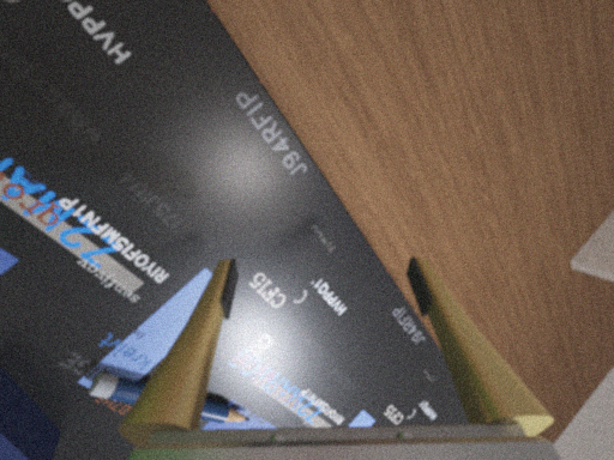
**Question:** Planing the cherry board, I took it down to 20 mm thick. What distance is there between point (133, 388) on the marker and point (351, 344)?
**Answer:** roughly 158 mm

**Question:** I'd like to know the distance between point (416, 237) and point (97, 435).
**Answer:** roughly 1556 mm

